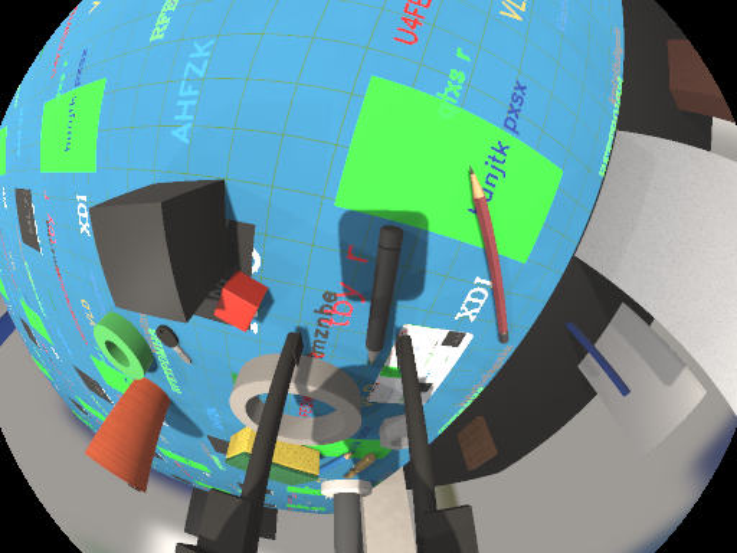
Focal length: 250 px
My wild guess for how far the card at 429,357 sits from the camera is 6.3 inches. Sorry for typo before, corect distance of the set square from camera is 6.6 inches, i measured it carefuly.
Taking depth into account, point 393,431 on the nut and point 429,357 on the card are 3.4 inches apart.
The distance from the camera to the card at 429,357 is 6.5 inches.
